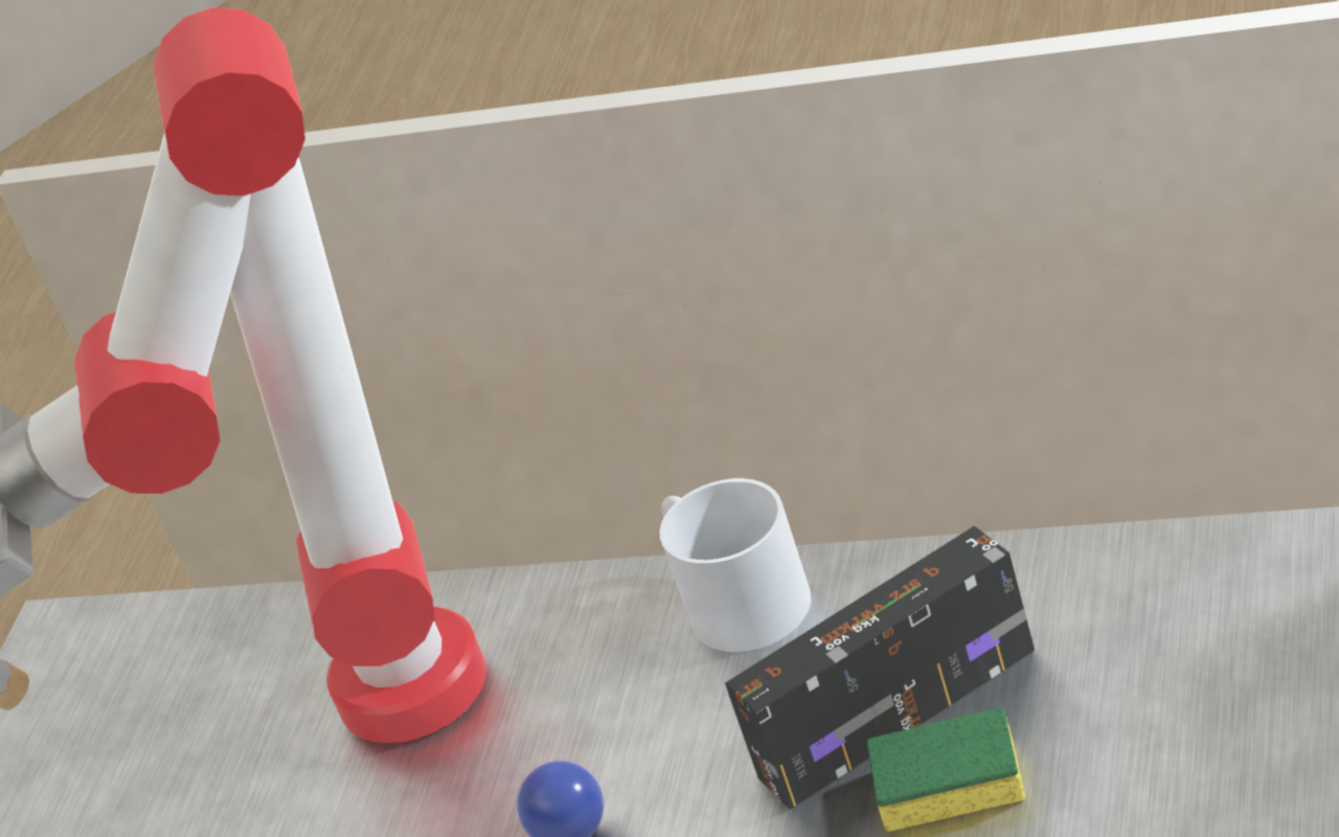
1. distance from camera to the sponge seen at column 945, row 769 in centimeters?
177 cm.
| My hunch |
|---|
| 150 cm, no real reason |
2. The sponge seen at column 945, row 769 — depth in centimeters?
177 cm.
